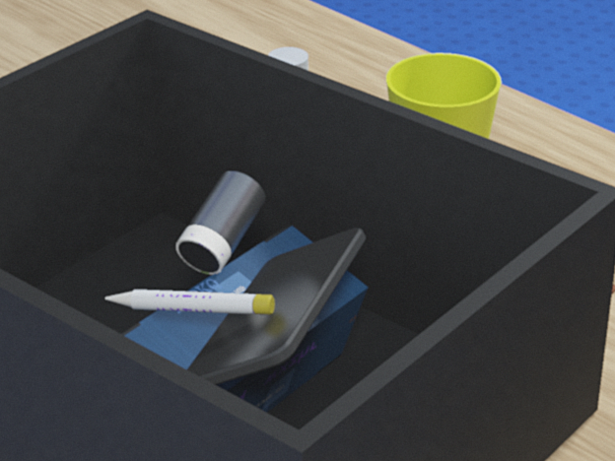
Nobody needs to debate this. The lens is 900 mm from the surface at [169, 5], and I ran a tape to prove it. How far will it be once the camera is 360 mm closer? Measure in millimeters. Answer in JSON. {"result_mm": 540}
